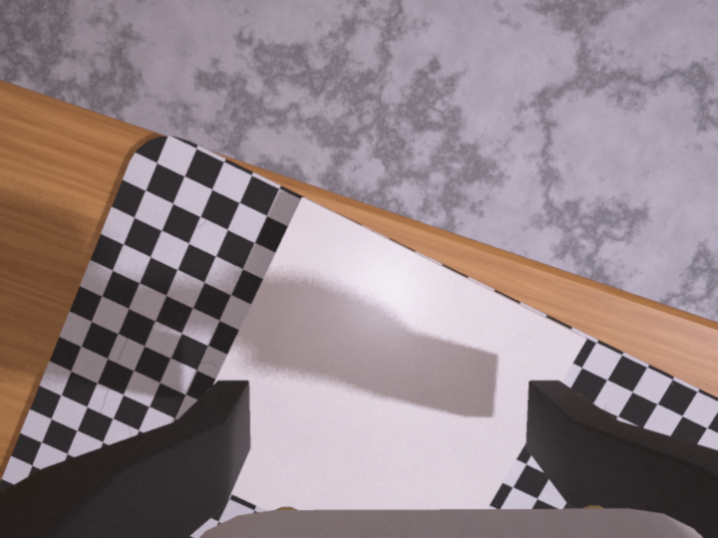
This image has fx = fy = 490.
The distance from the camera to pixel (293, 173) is 35.9 inches.
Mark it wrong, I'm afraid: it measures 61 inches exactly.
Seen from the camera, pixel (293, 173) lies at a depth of 61 inches.
